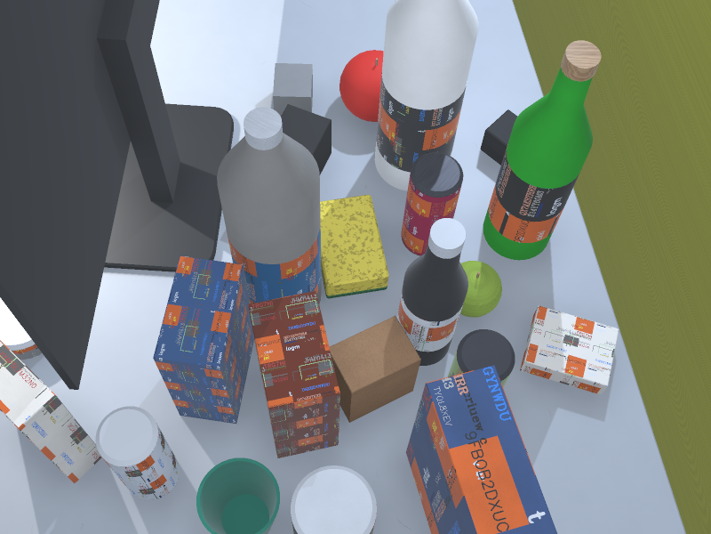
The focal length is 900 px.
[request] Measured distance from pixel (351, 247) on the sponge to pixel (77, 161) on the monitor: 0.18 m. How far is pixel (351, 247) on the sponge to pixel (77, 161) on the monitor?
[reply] 0.18 m
